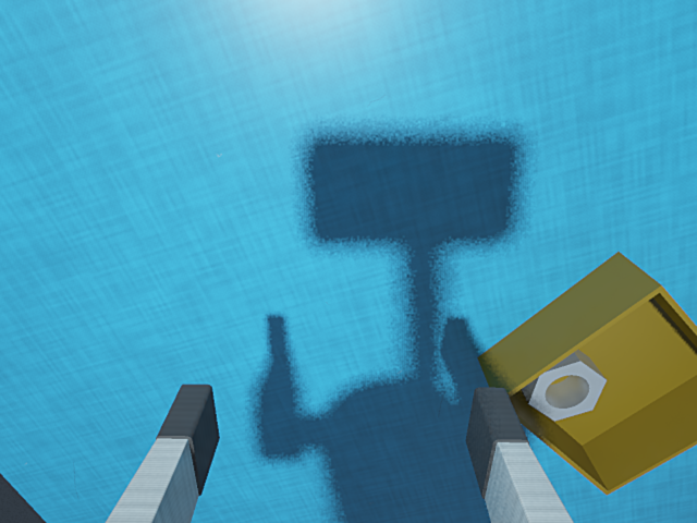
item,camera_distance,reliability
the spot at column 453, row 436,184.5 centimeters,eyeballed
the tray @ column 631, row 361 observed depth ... 23 centimeters
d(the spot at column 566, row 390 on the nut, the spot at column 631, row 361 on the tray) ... 3.6 centimeters
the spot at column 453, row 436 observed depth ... 25.7 centimeters
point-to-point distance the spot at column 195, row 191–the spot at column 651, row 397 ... 25.1 centimeters
